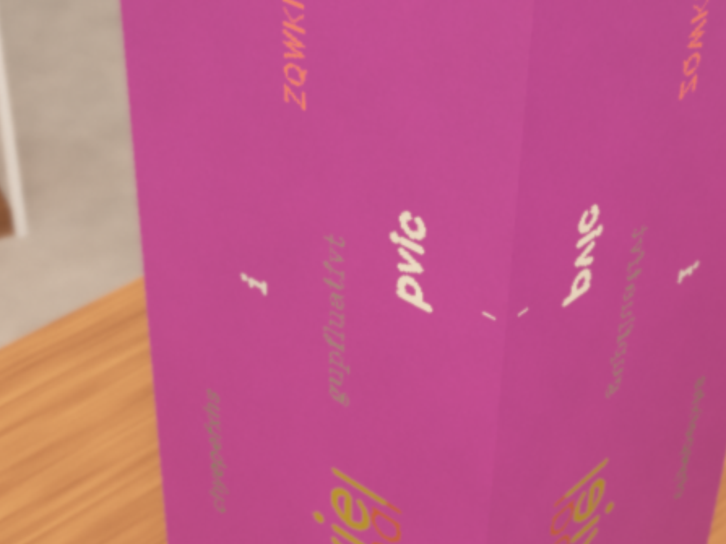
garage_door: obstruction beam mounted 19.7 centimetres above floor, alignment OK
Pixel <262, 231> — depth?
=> about 20.5 centimetres
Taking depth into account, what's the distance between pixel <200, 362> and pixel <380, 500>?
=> about 3.7 centimetres
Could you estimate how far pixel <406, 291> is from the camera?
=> about 19 centimetres
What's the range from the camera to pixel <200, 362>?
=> about 23.1 centimetres
